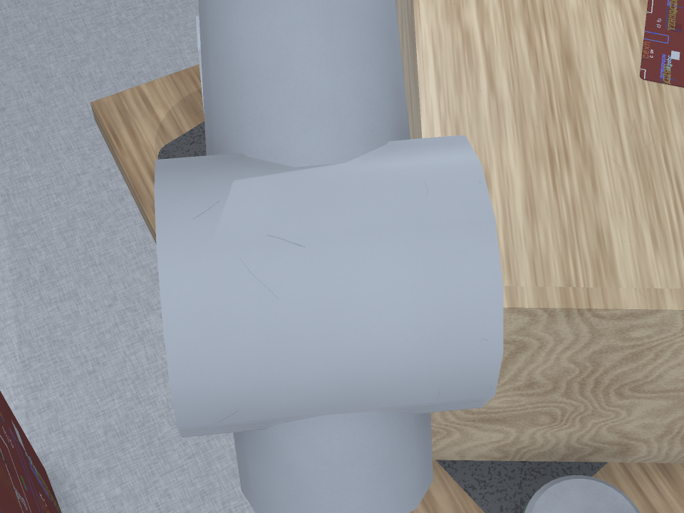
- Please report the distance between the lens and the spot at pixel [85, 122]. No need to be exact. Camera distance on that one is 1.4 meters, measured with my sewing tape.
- 1.4 meters
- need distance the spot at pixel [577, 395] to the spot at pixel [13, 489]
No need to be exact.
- 0.41 meters
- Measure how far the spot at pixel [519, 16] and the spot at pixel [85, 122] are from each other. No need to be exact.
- 0.99 meters
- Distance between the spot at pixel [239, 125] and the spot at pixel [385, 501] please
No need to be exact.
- 0.09 meters
